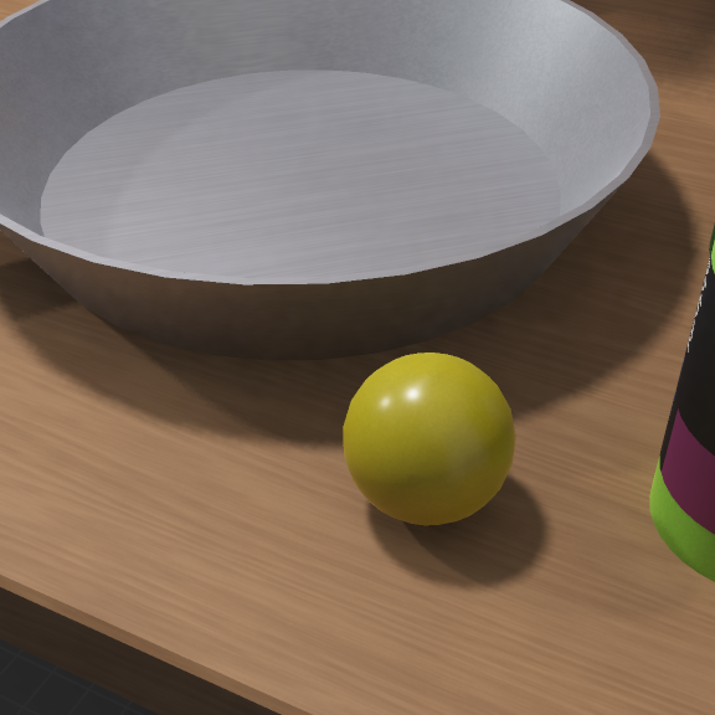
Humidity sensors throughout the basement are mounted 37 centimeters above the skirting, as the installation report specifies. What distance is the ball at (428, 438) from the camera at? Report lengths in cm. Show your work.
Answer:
Real size ≈ 4.1 cm
Edges: (344, 438), (515, 438)
Size in pixels = 515 - 344 = 171 px
Focal length ≈ 1090 px
Distance = focal length · real size / size in pixels = 1090 · 4.1 / 171 = 26.1 cm
